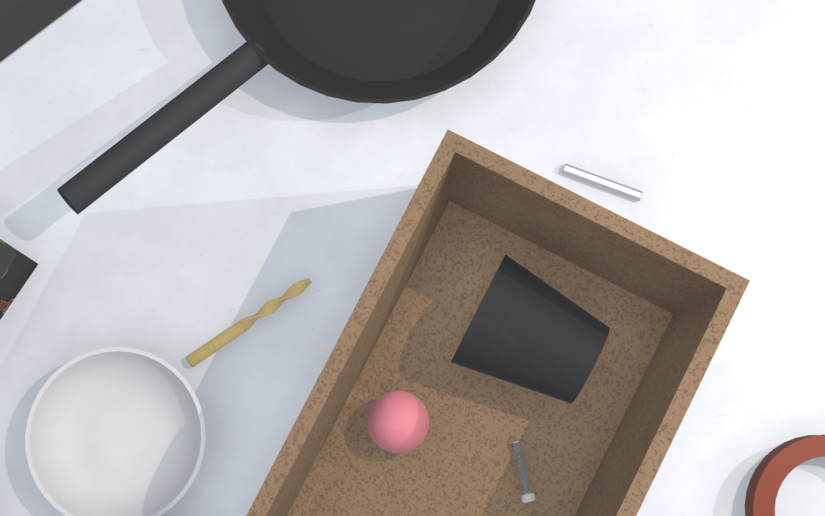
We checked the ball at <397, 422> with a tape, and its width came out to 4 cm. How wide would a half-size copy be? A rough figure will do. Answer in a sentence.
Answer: It works out to 2 cm.
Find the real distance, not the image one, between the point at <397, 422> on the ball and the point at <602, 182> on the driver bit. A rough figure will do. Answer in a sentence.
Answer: I get 22 cm.
